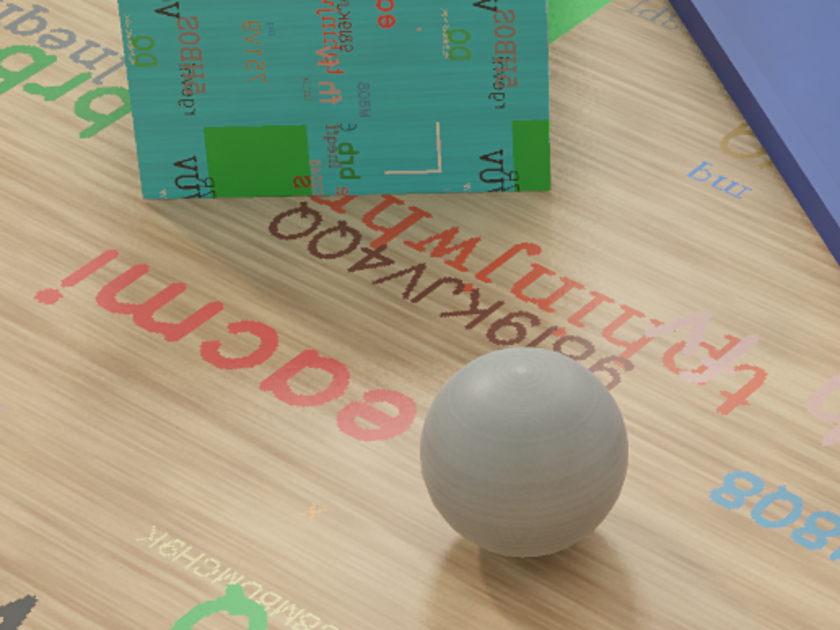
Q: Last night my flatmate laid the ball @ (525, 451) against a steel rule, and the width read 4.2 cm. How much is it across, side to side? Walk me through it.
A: Physical span = 4.2 cm, as given
So the width is 4.2 cm.
